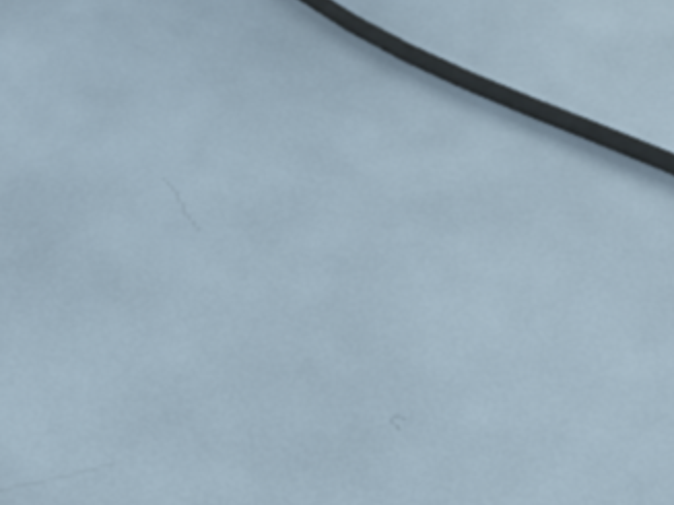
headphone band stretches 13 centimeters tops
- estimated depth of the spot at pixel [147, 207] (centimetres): 30
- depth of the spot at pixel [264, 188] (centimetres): 31
